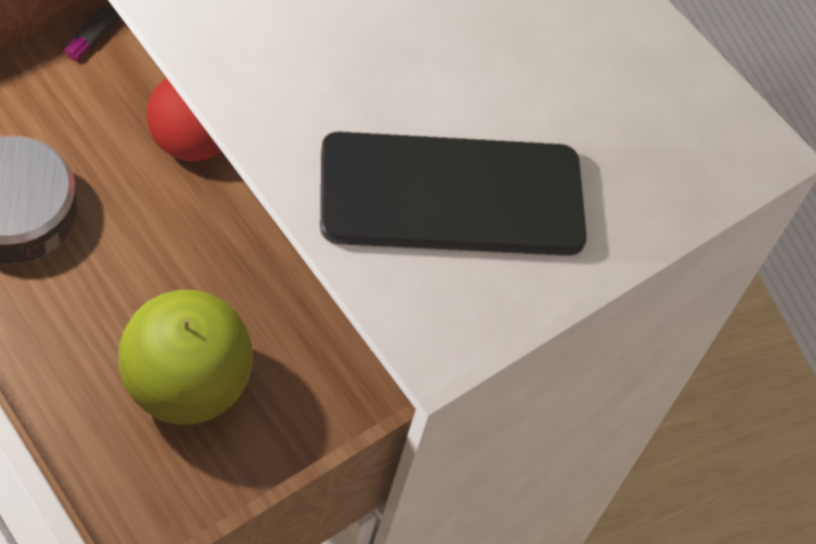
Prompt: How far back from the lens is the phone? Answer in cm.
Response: 89.4 centimeters

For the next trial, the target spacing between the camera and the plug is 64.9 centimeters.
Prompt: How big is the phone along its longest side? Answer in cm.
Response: 15.2 centimeters

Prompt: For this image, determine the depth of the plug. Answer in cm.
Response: 113.2 centimeters

